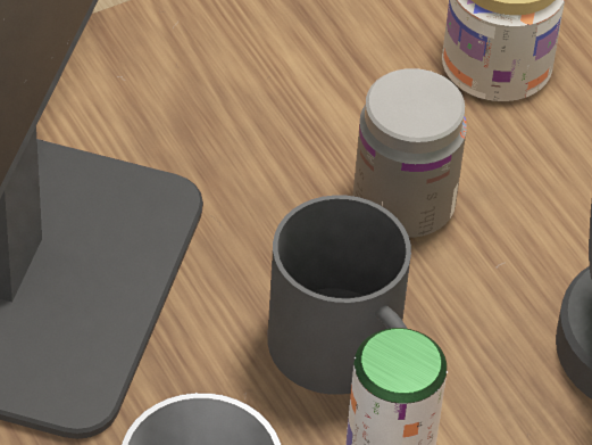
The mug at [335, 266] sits 1.6 m from the camera.
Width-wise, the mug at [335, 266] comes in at 0.08 m.
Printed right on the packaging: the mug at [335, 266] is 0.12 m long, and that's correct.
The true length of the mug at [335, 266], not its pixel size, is 0.12 m.
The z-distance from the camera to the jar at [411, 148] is 1.52 m.
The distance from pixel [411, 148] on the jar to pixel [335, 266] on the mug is 0.09 m.
